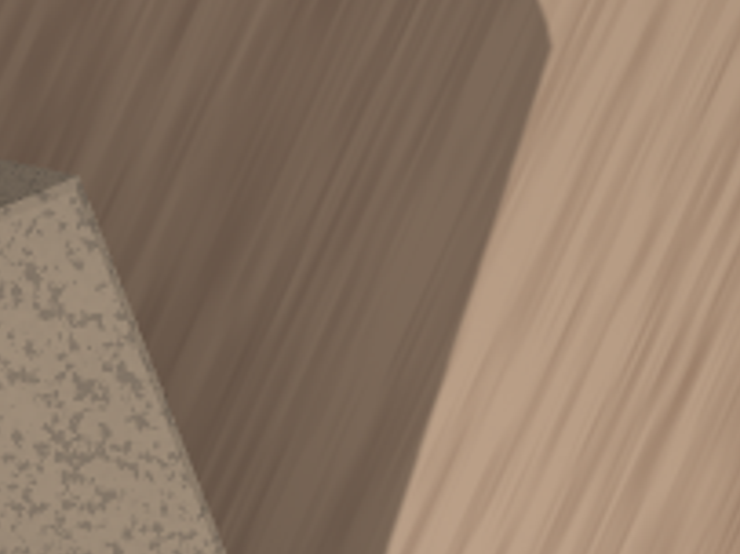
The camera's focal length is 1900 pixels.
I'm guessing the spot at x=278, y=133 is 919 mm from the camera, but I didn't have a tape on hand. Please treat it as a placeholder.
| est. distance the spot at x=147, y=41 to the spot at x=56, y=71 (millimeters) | 10 |
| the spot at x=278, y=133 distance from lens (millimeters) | 192 |
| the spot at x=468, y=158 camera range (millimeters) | 200 |
